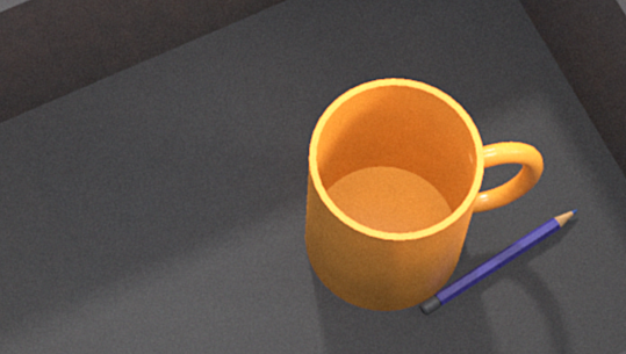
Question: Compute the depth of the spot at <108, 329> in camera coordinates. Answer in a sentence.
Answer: The spot at <108, 329> has a depth from the camera of 37.4 inches.

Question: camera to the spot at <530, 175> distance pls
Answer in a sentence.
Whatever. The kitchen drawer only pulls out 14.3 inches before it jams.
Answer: Along the camera's viewing axis, the spot at <530, 175> is 36.3 inches out.

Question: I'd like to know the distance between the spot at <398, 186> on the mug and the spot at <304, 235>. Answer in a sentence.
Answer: The Euclidean distance from the spot at <398, 186> on the mug to the spot at <304, 235> measures 2.2 inches.

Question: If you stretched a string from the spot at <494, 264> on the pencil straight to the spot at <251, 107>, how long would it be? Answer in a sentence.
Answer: A straight line from the spot at <494, 264> on the pencil to the spot at <251, 107> would be 6.2 inches long.

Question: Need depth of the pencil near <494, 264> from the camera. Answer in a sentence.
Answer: The pencil near <494, 264> sits 37.9 inches from the camera.

